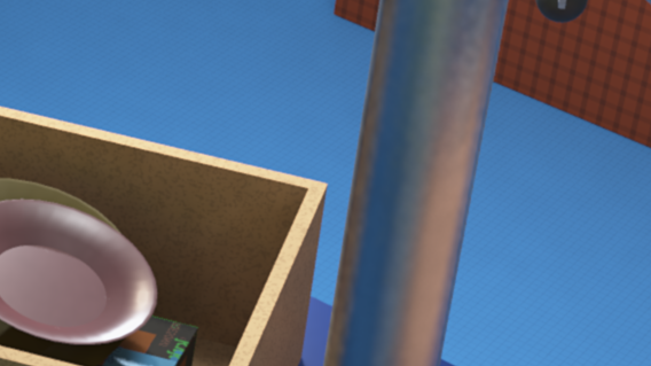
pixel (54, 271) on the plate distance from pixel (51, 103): 1.69m
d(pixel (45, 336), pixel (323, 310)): 0.36m
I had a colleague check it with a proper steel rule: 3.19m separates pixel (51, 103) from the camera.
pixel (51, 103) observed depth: 3.19m
